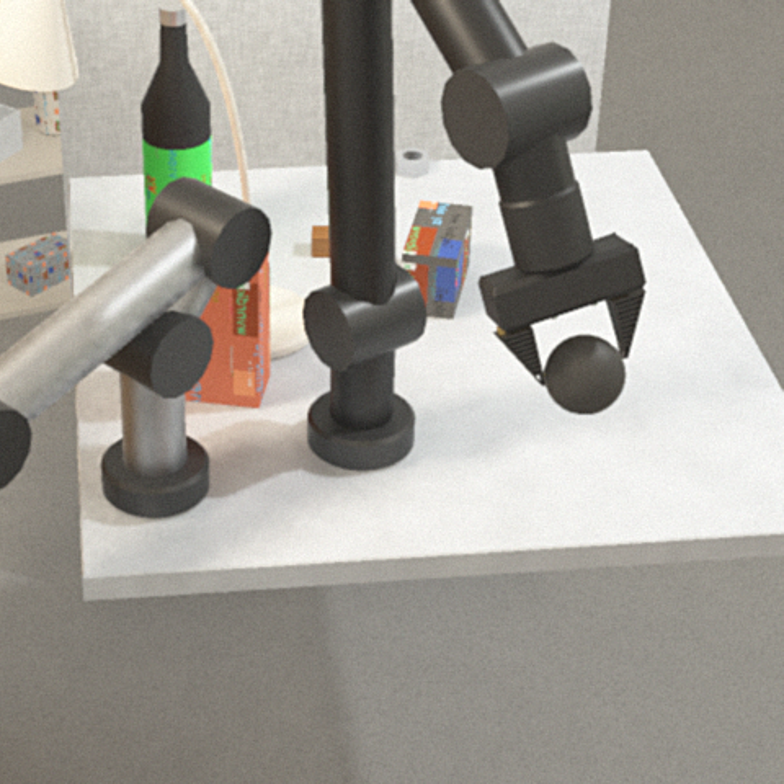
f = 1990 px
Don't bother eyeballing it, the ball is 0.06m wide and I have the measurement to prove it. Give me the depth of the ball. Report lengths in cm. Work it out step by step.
Actual span = 6.0 cm (given)
Edge pixels: (544, 374), (624, 374)
Span in the image = 624 - 544 = 80 px
Depth = focal length * actual span / span in the image = 1990 * 6.0 / 80 = 149.2 cm
